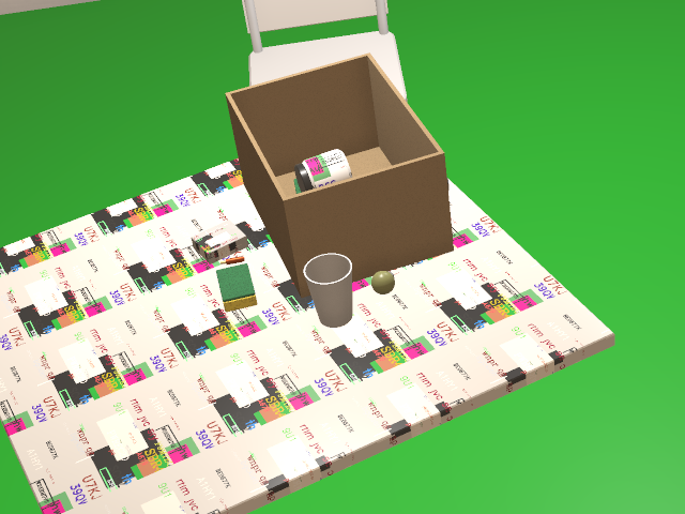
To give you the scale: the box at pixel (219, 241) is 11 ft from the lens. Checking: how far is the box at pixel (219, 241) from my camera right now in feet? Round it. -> 11 ft
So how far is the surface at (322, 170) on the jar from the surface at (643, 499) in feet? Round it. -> 5 ft
